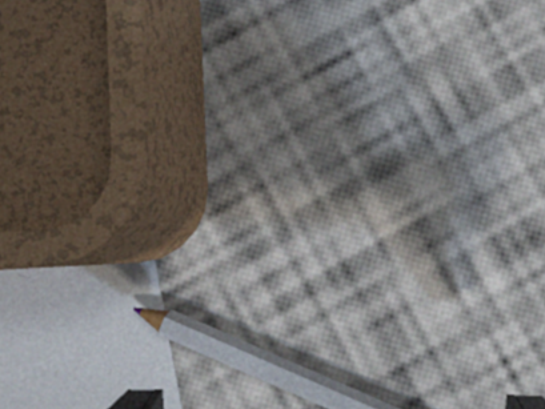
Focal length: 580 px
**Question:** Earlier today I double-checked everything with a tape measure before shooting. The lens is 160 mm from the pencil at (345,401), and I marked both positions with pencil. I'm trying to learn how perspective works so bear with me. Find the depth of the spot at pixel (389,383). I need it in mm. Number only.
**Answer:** 167

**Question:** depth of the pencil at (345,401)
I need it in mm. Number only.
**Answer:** 160

